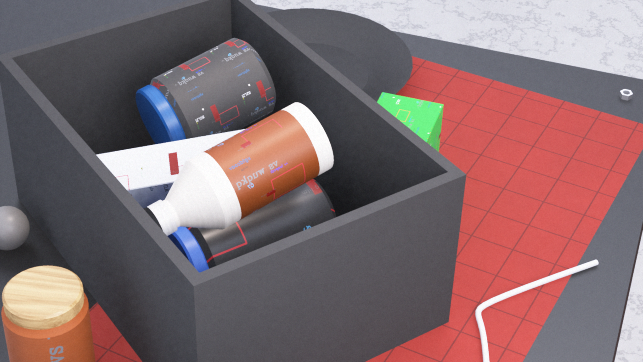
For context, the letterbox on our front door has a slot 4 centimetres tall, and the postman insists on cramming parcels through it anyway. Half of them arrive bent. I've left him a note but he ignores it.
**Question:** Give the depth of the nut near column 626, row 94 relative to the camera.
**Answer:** around 143.9 centimetres

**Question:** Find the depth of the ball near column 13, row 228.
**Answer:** around 117.8 centimetres

